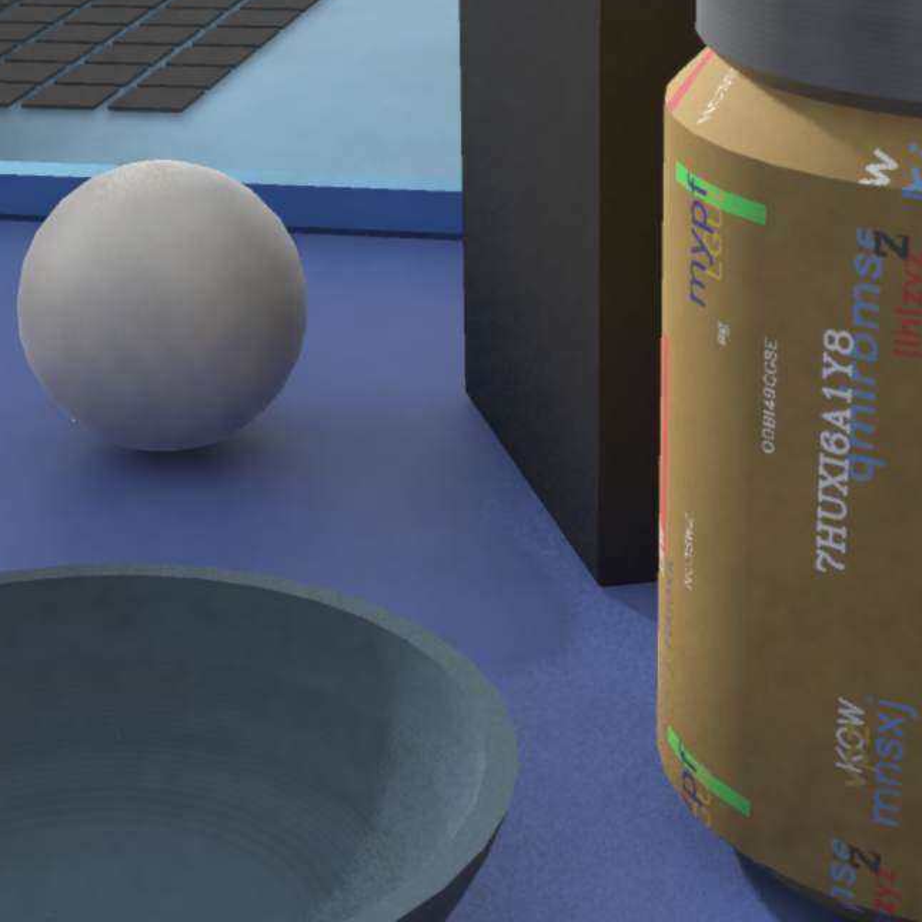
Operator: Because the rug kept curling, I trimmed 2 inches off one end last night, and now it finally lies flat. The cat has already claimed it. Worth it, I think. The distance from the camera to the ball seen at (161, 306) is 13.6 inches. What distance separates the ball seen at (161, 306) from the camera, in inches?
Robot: 13.6 inches
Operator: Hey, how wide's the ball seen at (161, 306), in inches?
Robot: roughly 1.6 inches
